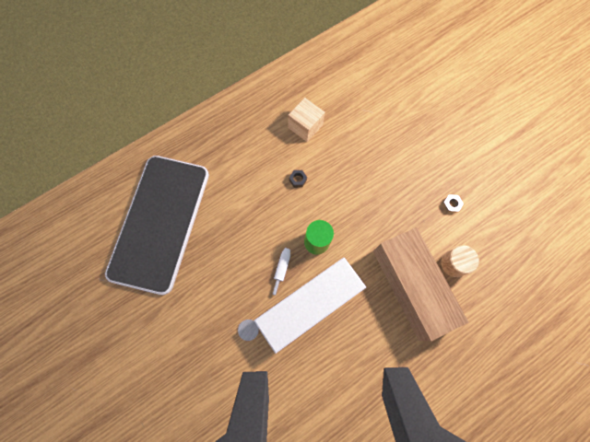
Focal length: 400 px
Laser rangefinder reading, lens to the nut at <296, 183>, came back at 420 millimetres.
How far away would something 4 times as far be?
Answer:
1680 millimetres
